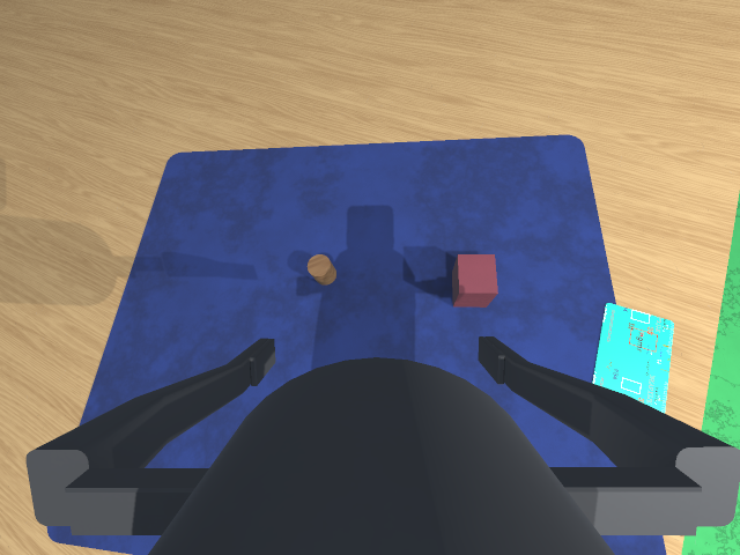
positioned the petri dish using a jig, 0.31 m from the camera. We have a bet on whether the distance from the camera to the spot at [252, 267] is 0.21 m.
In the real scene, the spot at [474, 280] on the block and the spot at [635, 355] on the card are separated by 0.154 m, point to point.
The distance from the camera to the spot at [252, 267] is 0.351 m.
